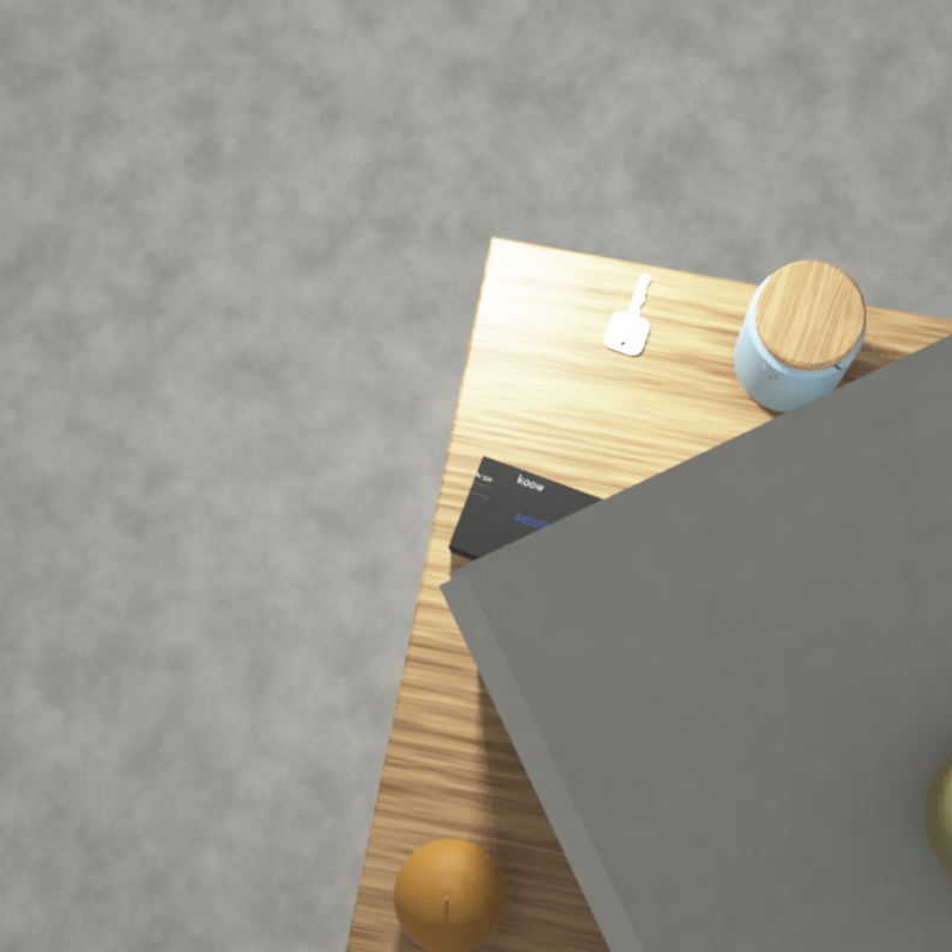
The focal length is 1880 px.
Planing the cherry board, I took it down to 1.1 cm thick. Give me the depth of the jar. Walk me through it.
Physical size ~ 7.3 cm
Edges: (749, 311), (851, 362)
Size in pixels = sqrt((851 - 749)**2 + (362 - 311)**2) = 114 px
Distance = focal length * physical size / size in pixels = 1880 * 7.3 / 114 = 120.4 cm
